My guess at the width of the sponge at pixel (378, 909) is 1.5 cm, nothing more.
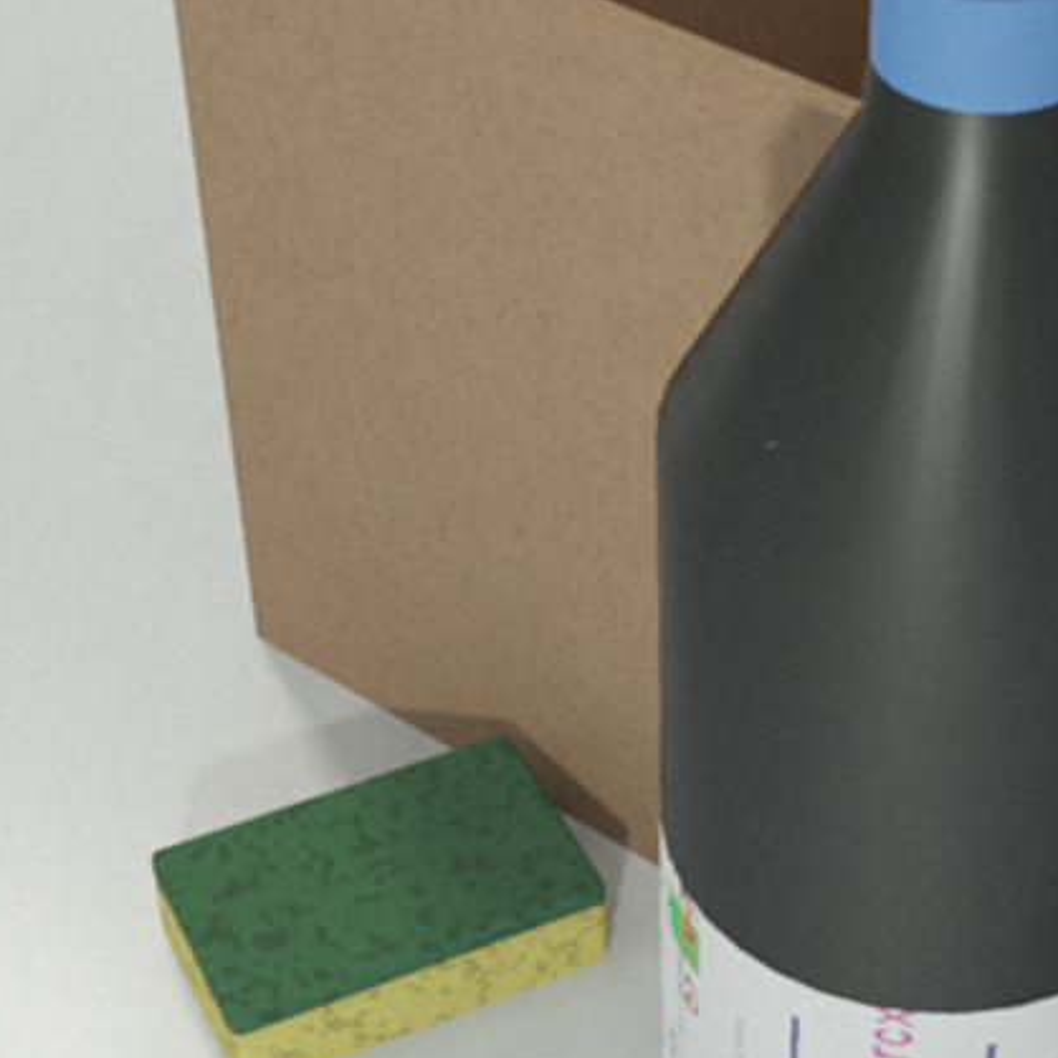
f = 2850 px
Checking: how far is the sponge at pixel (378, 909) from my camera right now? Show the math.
True span ≈ 5.9 cm
Edge pixels: (339, 789), (428, 1026)
Span in the image = sqrt((428 - 339)^2 + (1026 - 789)^2) = 253 px
Depth = focal length * true span / span in the image = 2850 * 5.9 / 253 = 66.5 cm
